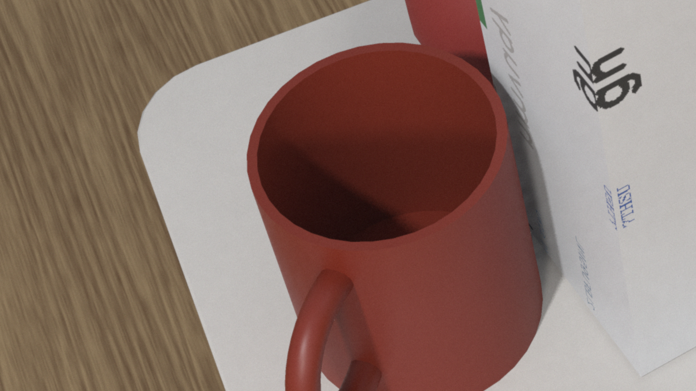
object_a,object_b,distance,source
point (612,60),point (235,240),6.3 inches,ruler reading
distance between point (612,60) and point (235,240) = 6.3 inches
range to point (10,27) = 40.1 inches
